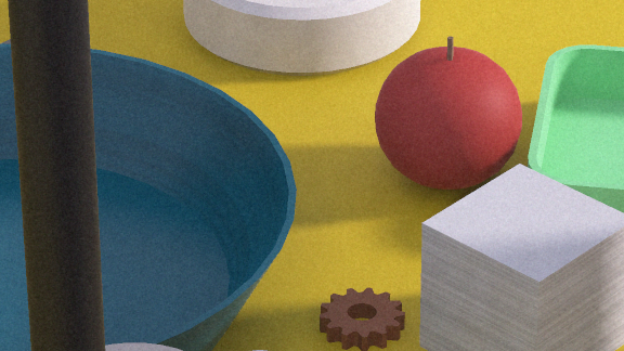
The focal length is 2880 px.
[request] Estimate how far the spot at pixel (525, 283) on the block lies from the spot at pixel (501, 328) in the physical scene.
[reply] approx. 2.8 cm
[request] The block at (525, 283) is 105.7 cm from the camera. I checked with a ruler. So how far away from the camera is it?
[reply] 105.7 cm
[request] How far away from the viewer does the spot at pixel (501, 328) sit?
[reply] approx. 107.7 cm
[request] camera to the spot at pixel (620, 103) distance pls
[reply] approx. 126.2 cm
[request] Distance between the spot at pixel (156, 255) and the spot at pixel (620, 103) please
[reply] approx. 23.1 cm
